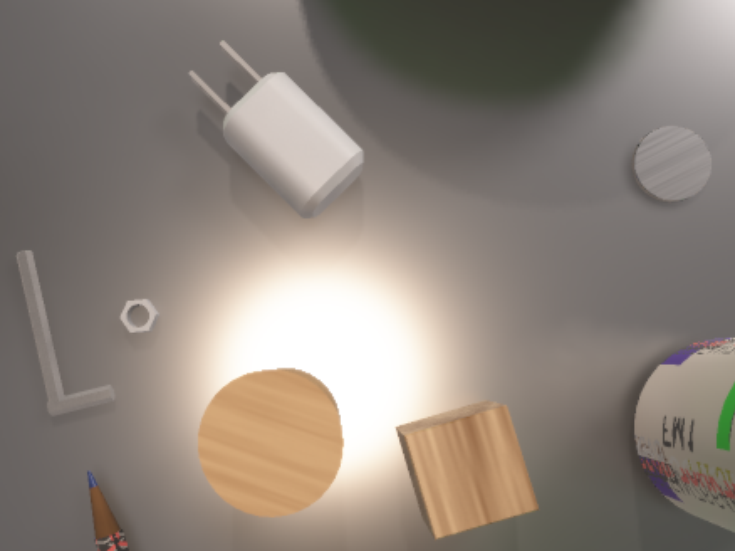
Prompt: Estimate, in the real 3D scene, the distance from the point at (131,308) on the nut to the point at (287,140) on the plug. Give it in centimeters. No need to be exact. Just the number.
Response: 7

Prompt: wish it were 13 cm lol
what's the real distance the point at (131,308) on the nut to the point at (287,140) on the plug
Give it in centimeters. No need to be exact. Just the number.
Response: 7

